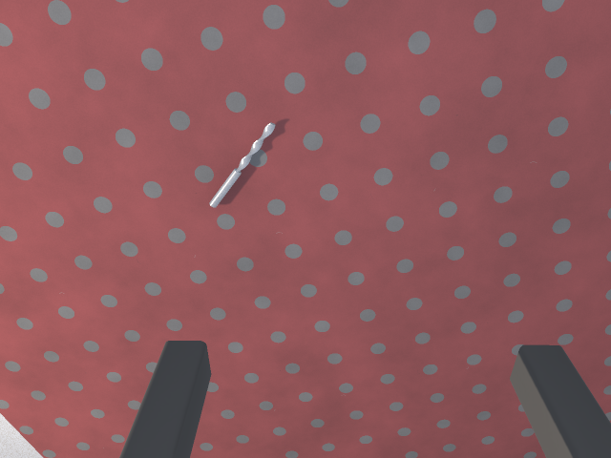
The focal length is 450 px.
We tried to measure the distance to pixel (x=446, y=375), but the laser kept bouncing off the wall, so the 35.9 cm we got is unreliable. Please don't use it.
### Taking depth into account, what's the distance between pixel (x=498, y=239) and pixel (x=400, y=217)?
8.1 cm

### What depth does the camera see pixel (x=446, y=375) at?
42.1 cm

